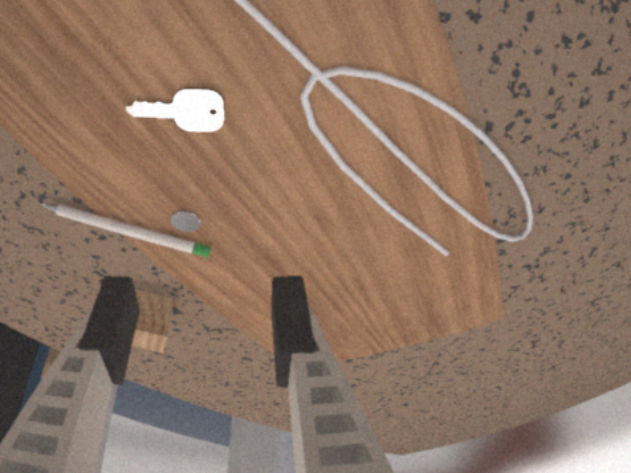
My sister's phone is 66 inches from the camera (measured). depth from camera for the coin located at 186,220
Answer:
Somewhere near 9.5 inches.
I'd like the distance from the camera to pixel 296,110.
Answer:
Approximately 7.5 inches.
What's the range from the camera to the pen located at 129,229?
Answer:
Looks like 9.5 inches.
